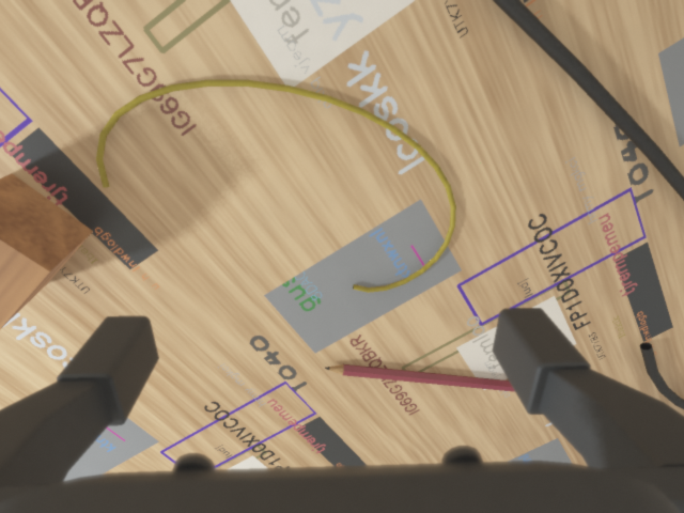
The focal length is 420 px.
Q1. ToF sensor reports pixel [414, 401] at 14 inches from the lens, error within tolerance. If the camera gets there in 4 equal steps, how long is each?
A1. 3.5 inches.

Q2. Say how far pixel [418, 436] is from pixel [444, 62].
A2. 12 inches.

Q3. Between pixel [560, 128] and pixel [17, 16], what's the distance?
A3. 12 inches.

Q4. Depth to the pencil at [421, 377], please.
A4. 13.1 inches.

